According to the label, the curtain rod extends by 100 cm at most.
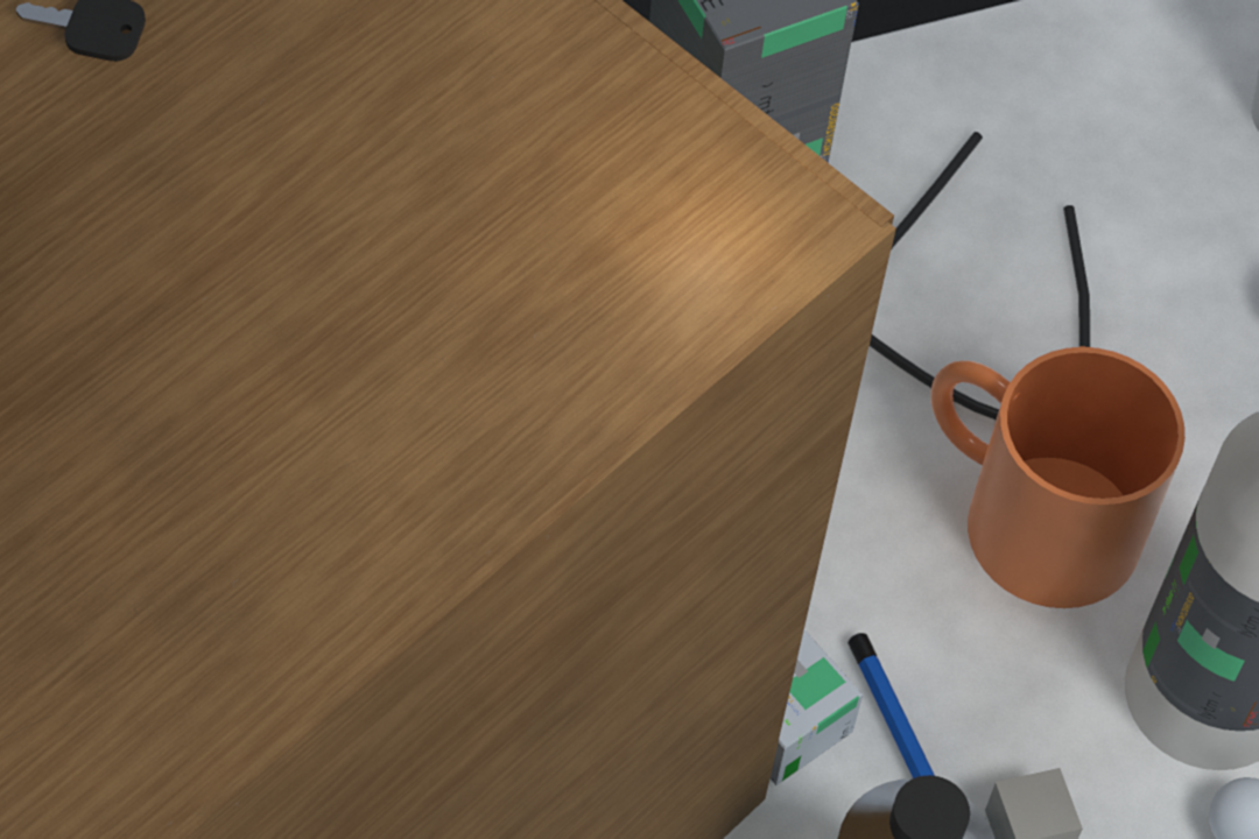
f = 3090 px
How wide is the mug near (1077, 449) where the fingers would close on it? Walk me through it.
Distance from the camera ≈ 137.4 cm
Opposite edges: (974, 489), (1178, 464)
Apparent size = √((1178 − 974)² + (489 − 464)²) = 206 px
Physical size = distance from the camera × apparent size ÷ focal length = 137.4 × 206 ÷ 3090 = 9.2 cm
